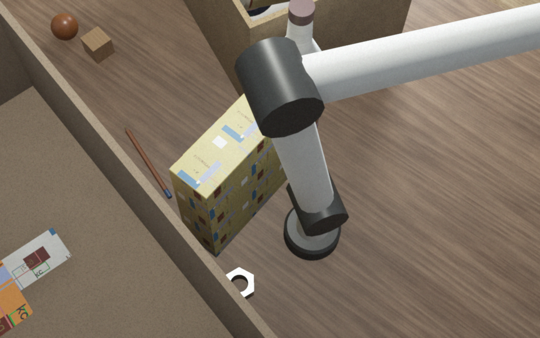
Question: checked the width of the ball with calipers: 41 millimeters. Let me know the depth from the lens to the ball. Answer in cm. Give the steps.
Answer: Actual size = 4.1 cm (as stated)
Edge pixels: (50, 26), (78, 26)
Size in the image = 78 − 50 = 28 px
Focal length ≈ 710 px
Depth = focal length × actual size ÷ size in the image = 710 × 4.1 ÷ 28 = 104.0 cm
